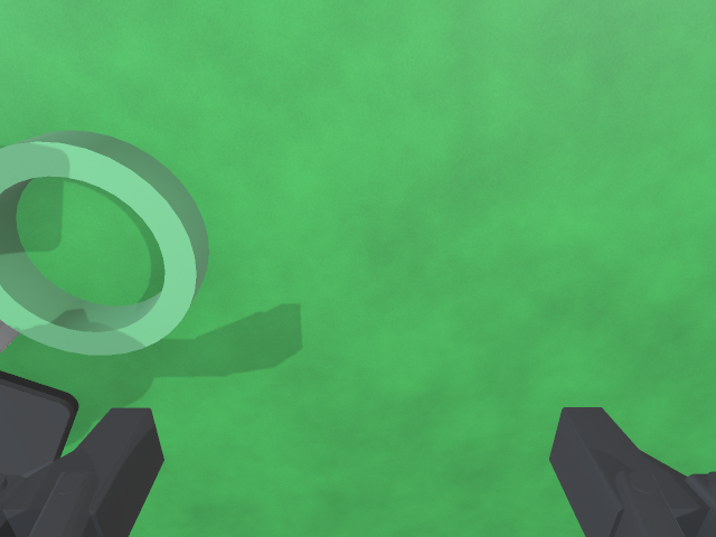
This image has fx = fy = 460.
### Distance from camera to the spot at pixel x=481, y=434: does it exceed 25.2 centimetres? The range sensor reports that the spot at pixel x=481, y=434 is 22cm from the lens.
No.

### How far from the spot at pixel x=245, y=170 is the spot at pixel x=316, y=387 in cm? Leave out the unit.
9.9

